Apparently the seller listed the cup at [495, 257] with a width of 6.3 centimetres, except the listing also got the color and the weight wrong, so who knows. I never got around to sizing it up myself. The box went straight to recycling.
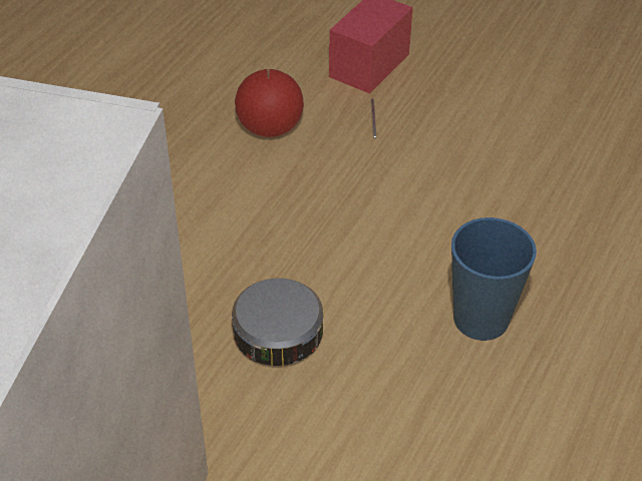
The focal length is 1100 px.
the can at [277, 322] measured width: 8.2 centimetres
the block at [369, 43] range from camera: 124.3 centimetres
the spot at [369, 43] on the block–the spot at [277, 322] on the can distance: 39.5 centimetres
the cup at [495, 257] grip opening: 6.6 centimetres
